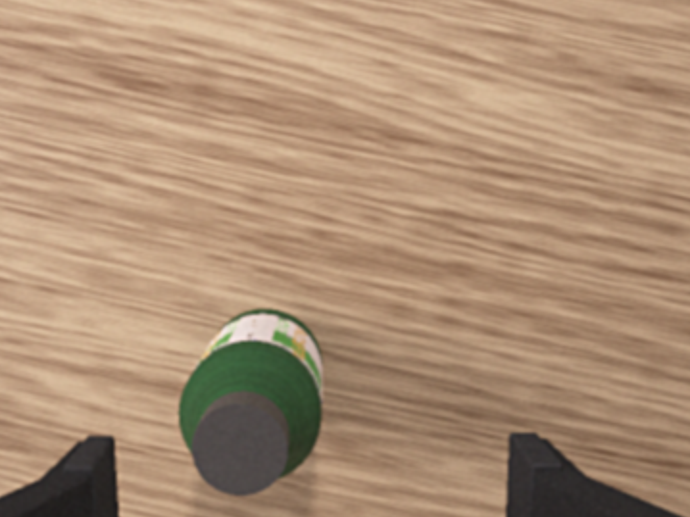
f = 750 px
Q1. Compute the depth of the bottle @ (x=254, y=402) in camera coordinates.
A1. around 231 millimetres

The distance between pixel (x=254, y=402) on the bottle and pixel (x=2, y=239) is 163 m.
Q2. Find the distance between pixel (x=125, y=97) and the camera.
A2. around 317 millimetres

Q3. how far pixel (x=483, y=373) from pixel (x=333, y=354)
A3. around 67 millimetres

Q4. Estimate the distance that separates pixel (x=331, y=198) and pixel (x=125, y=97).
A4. around 98 millimetres

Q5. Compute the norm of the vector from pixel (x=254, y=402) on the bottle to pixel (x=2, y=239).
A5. About 163 millimetres, going by the photo. Is 163 m a typo?

